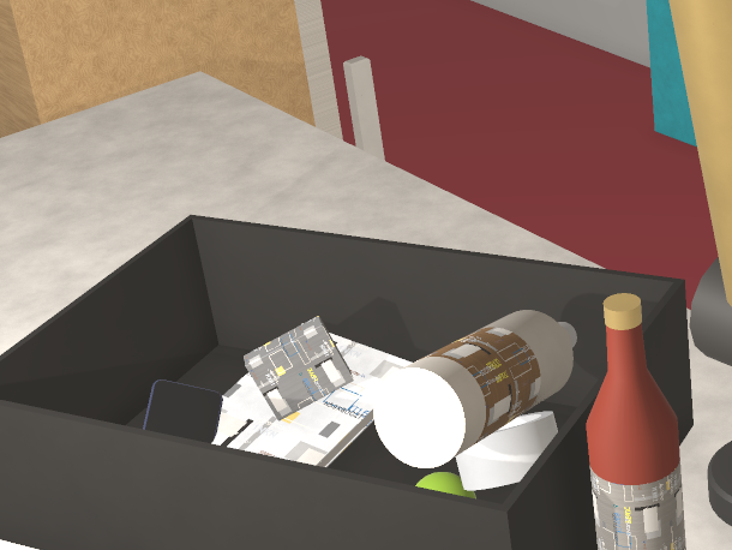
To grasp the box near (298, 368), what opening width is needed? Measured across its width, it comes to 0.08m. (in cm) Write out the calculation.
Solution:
Real span ≈ 8.0 cm (from the question)
There's nothing to calculate: the width is 8.0 cm.
